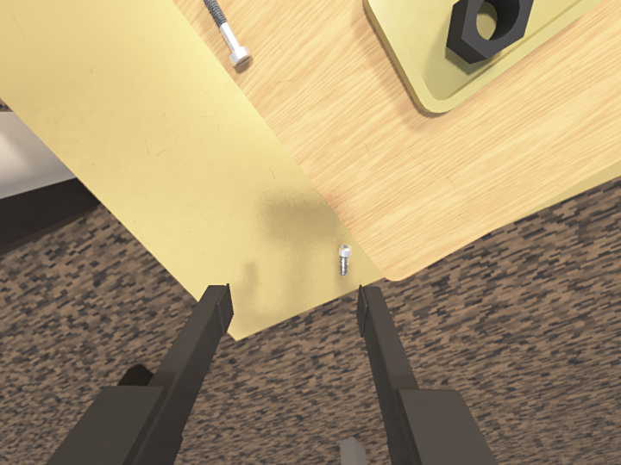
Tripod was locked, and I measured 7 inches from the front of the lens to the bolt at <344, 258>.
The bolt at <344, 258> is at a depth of 7 inches.
